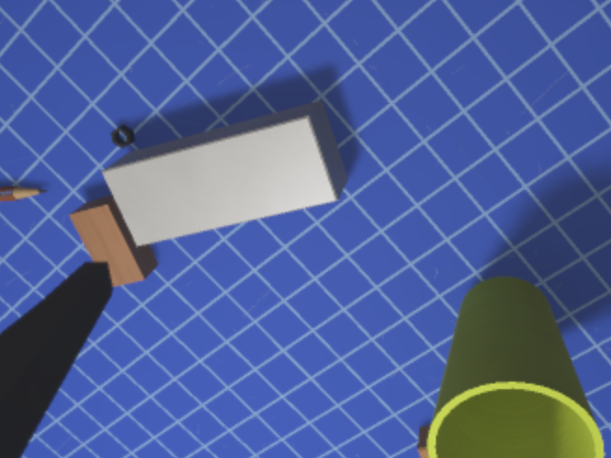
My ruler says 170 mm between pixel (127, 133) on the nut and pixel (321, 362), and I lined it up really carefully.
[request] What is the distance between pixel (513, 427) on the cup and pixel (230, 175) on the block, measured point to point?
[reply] Approximately 182 mm.
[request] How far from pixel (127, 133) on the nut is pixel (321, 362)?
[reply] 170 mm.
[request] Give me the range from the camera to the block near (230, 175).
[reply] Approximately 316 mm.
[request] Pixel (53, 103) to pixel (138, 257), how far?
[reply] Approximately 94 mm.
